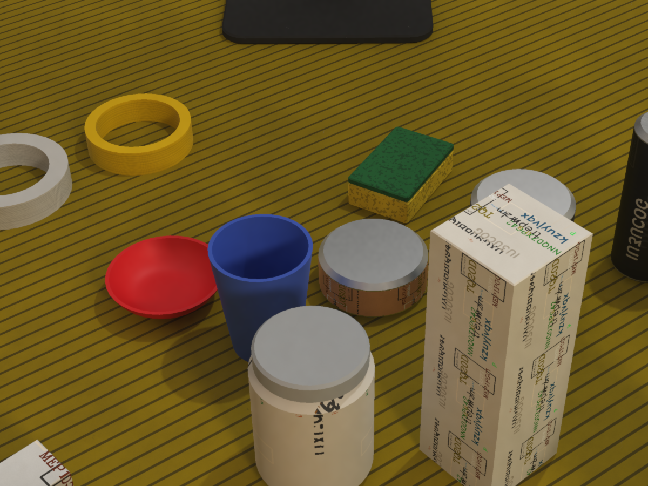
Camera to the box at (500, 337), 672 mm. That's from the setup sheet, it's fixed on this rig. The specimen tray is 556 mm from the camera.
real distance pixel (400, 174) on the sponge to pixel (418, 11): 315 mm
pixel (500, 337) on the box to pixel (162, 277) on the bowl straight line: 351 mm
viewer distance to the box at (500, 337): 672 mm
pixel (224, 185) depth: 1035 mm
